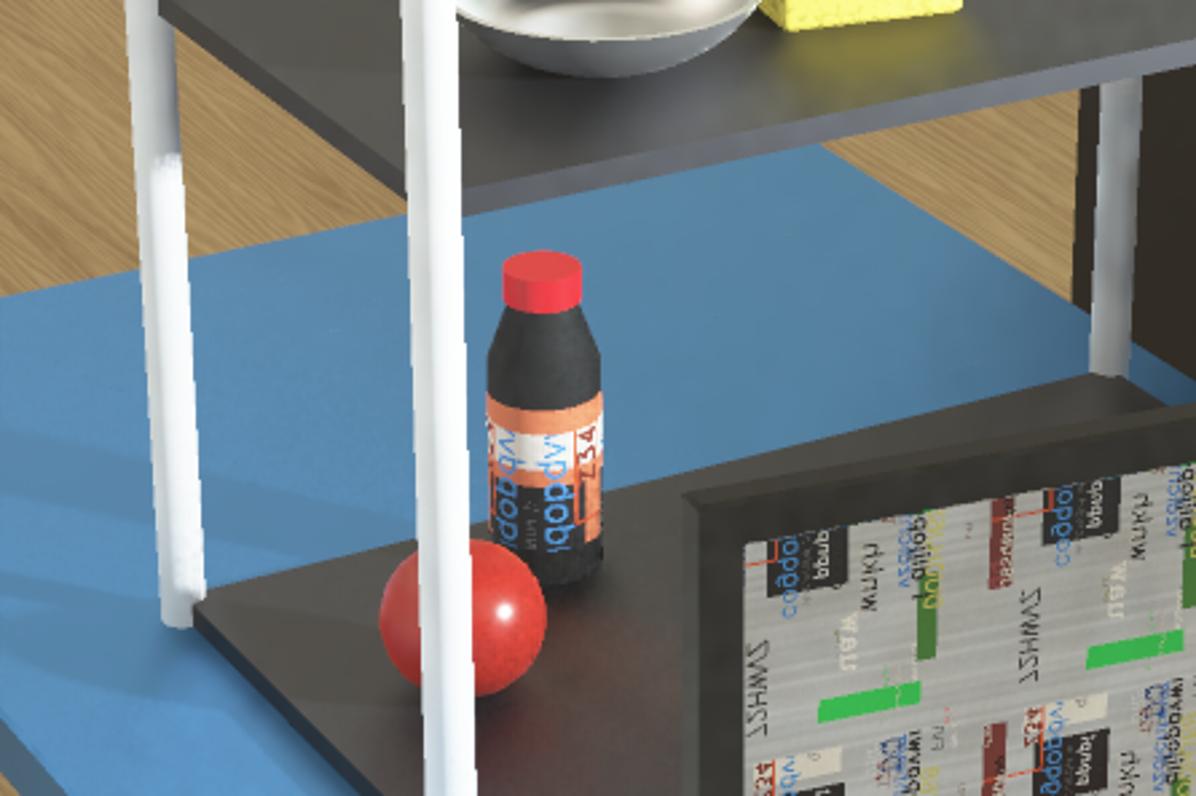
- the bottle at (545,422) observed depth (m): 1.69
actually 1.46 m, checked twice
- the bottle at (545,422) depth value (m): 1.46
